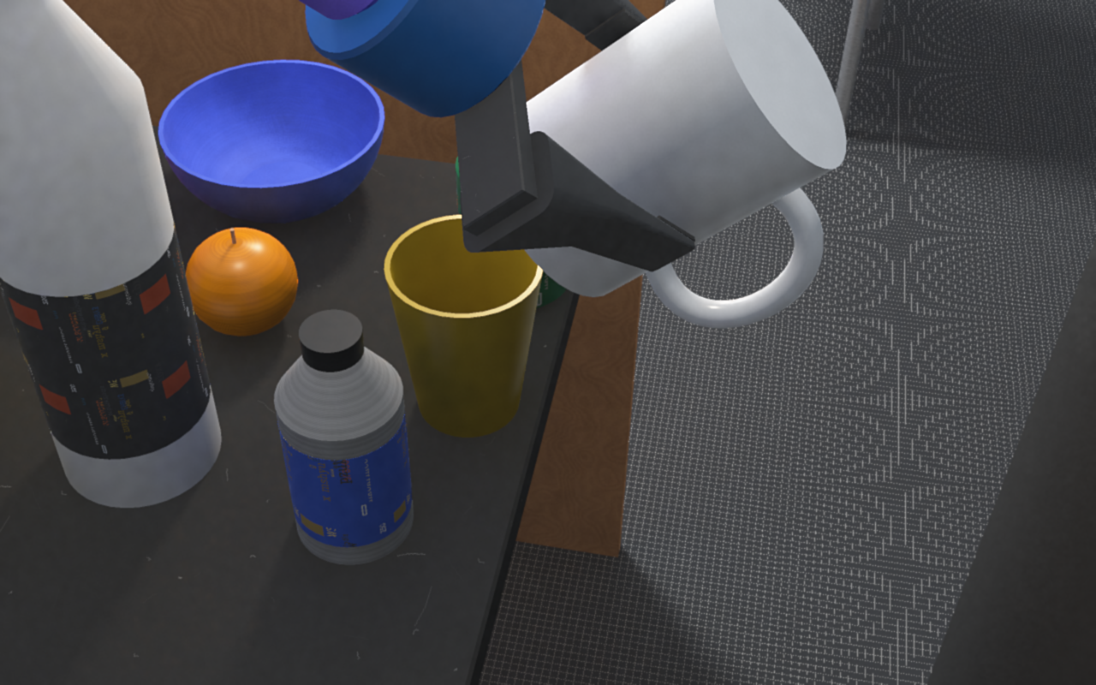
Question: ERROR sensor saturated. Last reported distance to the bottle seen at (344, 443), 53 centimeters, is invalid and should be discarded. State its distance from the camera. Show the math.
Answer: Real span ≈ 6.1 cm
Opposite edges: (282, 447), (406, 426)
Span in the image = √((406 - 282)² + (447 - 426)²) = 126 px
Focal length ≈ 1350 px
Depth = focal length · real span / span in the image = 1350 · 6.1 / 126 = 65.4 cm
